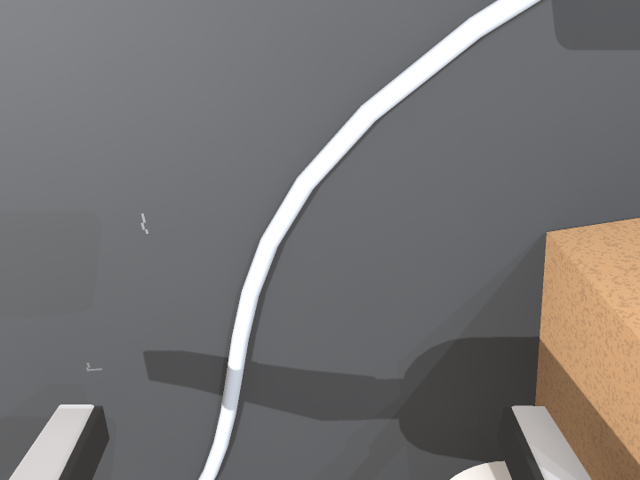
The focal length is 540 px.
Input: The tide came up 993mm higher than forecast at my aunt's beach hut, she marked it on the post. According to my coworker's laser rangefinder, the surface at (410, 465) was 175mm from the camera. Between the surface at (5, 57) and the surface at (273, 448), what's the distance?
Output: 127mm
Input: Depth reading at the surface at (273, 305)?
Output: 141mm
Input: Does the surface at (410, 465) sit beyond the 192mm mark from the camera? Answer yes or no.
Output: No
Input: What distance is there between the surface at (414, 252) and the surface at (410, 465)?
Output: 81mm
